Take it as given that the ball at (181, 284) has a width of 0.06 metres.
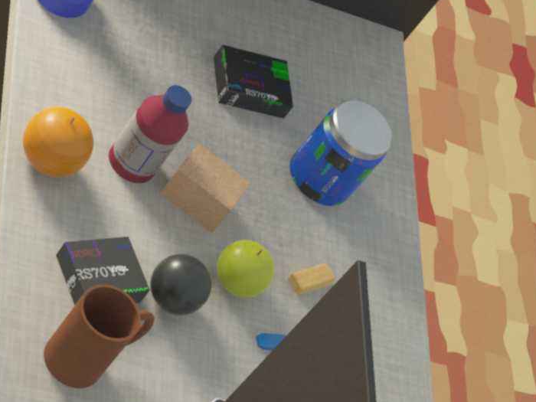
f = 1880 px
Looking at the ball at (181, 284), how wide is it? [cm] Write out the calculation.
Actual size ≈ 6.0 cm (given)
Answer: 6.0 cm
